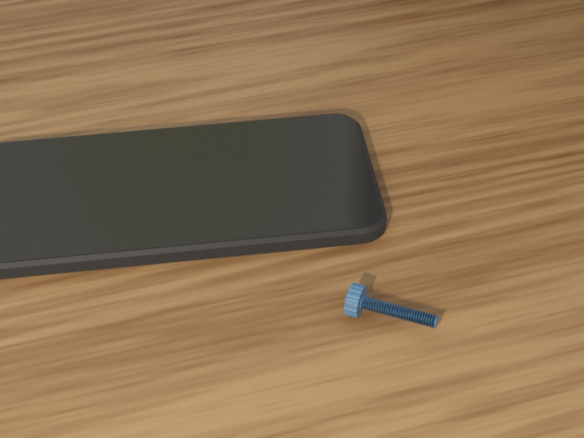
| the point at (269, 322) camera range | 17 inches |
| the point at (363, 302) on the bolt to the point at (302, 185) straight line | 3 inches |
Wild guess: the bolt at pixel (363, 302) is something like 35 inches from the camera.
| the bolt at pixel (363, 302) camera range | 17 inches |
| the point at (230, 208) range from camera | 18 inches |
